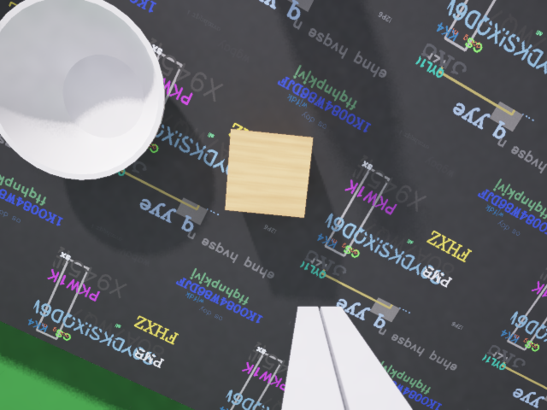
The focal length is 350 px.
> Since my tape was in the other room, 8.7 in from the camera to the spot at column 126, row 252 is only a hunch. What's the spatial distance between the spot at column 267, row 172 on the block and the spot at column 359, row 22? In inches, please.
4.5 in
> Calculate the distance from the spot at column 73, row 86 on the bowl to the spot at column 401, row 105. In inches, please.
8.1 in
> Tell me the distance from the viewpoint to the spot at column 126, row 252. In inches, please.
9.6 in
